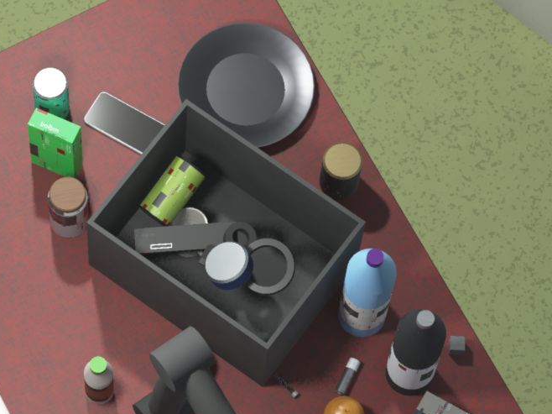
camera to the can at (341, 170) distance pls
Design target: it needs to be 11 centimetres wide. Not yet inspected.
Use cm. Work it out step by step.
Physical size ≈ 7.1 cm
Edges: (321, 167), (359, 174)
Size in the image = √((359 − 321)² + (174 − 167)²) = 39 px
Focal length ≈ 2730 px
Depth = focal length × physical size / size in the image = 2730 × 7.1 / 39 = 497.0 cm
